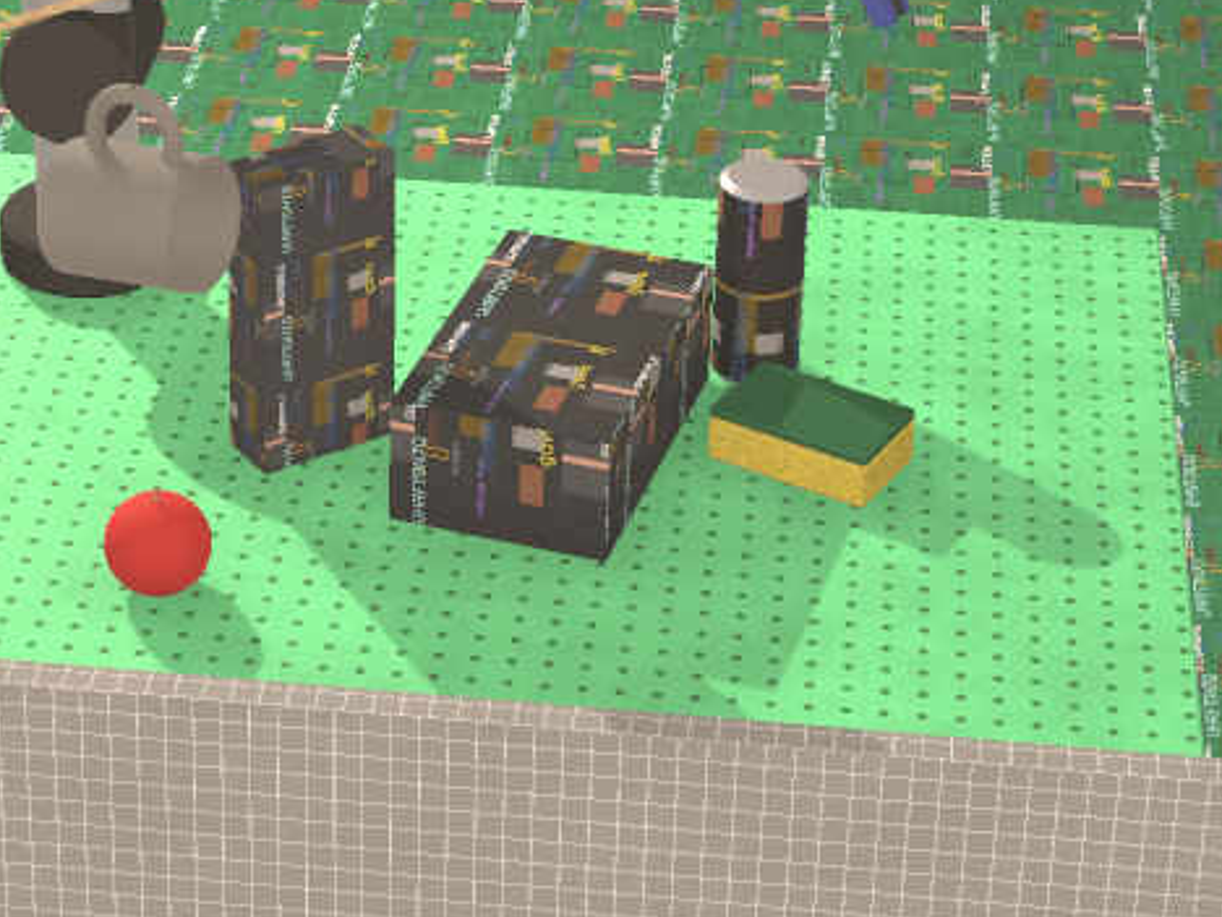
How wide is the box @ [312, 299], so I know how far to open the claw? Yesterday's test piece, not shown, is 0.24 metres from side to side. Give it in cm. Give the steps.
Distance from the camera ≈ 228.6 cm
Opposite edges: (228, 300), (392, 300)
Apparent size = 392 - 228 = 164 px
Focal length ≈ 3970 px
True size = distance from the camera * apparent size / focal length = 228.6 * 164 / 3970 = 9.4 cm
